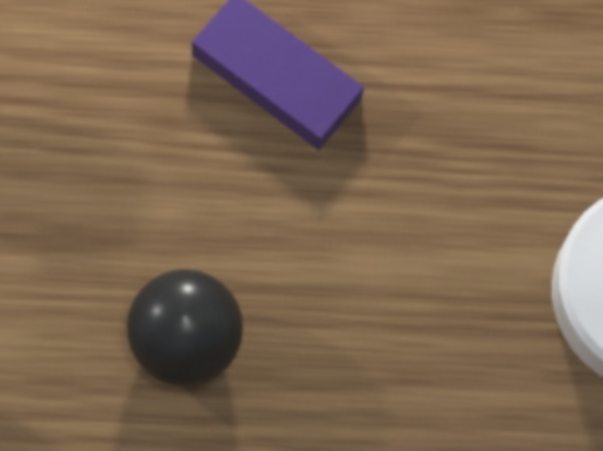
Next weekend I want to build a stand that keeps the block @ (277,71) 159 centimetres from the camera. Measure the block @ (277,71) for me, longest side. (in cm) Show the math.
Distance from the camera ~ 121.1 cm
Edge pixels: (211, 21), (343, 120)
Apparent size = sqrt((343 - 211)**2 + (120 - 21)**2) = 165 px
Focal length ~ 2000 px
Actual size = distance from the camera * apparent size / focal length = 121.1 * 165 / 2000 = 10.0 cm
